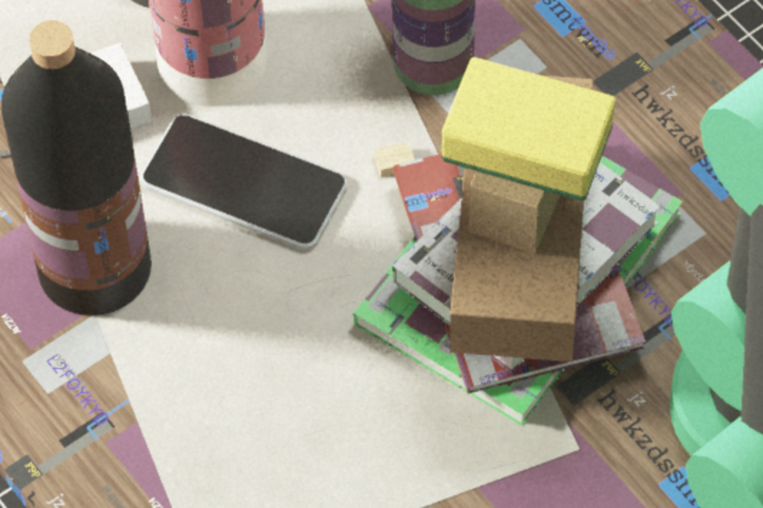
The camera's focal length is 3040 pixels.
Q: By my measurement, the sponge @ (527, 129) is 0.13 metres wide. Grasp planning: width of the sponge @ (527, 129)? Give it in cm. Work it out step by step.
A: Physical size = 13.0 cm (your figure)
There's nothing to calculate: the width is 13.0 cm.
